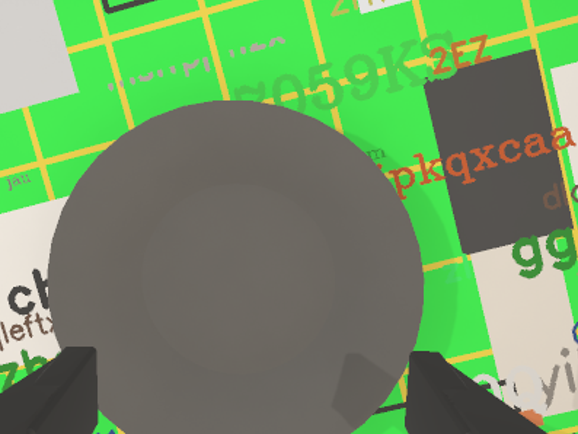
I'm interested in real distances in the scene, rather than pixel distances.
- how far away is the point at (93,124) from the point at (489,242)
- 6.7 in
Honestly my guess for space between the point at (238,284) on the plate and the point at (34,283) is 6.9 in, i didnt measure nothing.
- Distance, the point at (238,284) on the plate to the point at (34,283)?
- 3.5 in
